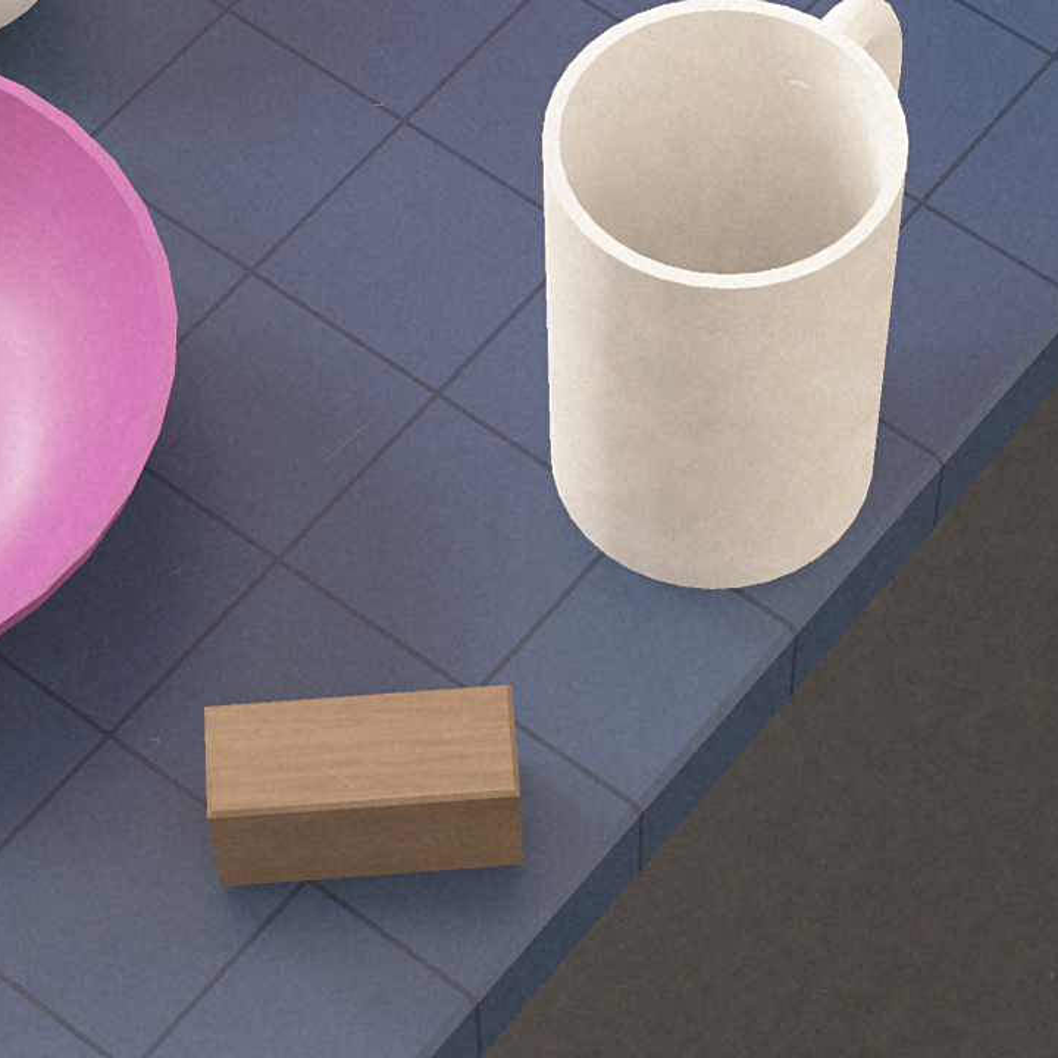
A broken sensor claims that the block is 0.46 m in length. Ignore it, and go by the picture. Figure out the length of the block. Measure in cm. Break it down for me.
Distance from the camera: about 71.8 cm
Endpoints: (207, 797), (518, 774)
Size in the image = sqrt((518 - 207)^2 + (797 - 774)^2) = 312 px
Focal length: about 3690 px
Real size = distance from the camera * size in the image / focal length = 71.8 * 312 / 3690 = 6.1 cm
